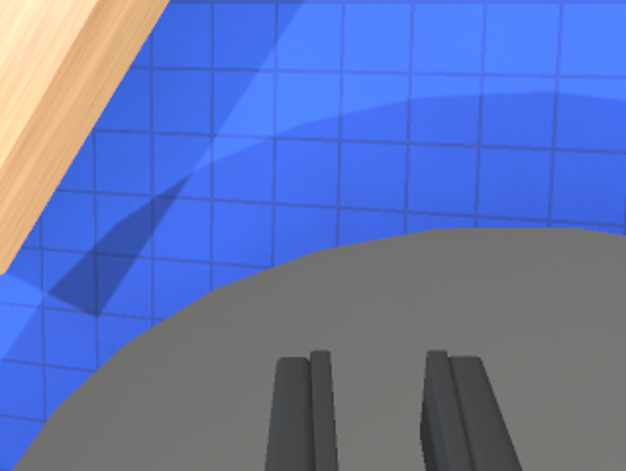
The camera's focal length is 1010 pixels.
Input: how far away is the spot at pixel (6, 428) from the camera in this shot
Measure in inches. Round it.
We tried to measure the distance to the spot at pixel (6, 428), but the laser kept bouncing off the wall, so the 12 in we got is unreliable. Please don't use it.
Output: 9 in
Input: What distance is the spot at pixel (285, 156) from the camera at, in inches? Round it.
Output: 8 in
